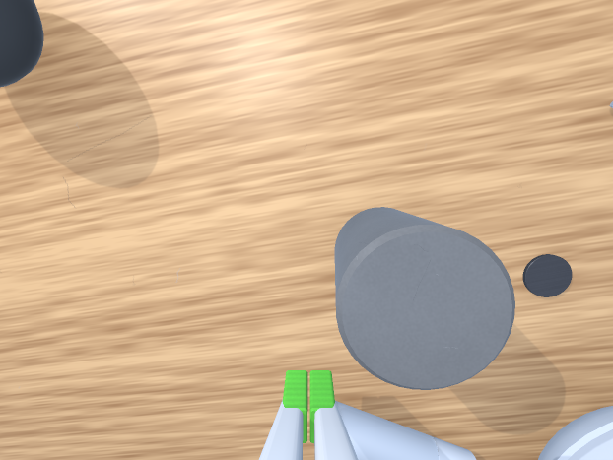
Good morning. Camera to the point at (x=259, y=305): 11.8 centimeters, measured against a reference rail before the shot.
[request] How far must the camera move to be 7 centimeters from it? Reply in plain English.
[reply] Going by the figure you gave, it's 4.8 centimeters.
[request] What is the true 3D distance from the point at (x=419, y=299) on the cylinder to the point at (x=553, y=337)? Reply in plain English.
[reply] From the point at (x=419, y=299) on the cylinder to the point at (x=553, y=337) it is 9.3 centimeters.
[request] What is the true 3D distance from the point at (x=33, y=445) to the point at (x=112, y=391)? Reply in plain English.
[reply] Between the point at (x=33, y=445) and the point at (x=112, y=391), the distance is 5.4 centimeters.
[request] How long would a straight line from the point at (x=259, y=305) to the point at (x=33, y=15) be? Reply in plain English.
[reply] The direct distance between the point at (x=259, y=305) and the point at (x=33, y=15) works out to 12.5 centimeters.
